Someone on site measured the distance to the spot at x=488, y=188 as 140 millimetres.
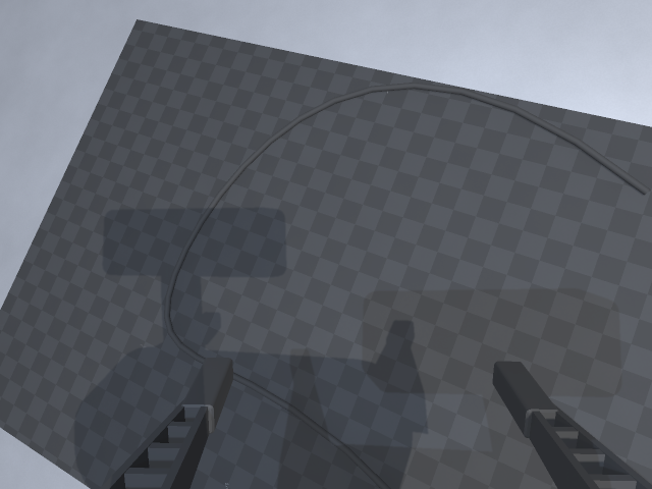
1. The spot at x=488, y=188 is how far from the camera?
140 millimetres
